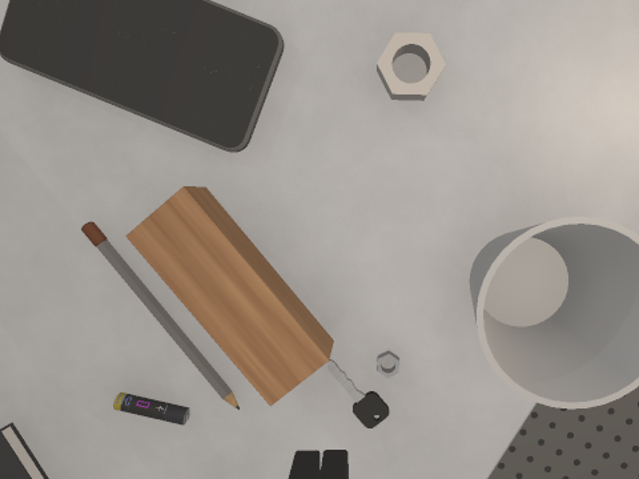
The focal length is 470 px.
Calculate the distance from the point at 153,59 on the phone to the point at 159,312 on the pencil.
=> 5.8 inches
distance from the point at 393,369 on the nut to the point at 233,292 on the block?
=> 4.2 inches
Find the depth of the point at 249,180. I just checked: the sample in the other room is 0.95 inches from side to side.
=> 11.2 inches
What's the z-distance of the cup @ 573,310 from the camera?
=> 10 inches
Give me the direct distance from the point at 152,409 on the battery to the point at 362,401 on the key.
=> 5 inches
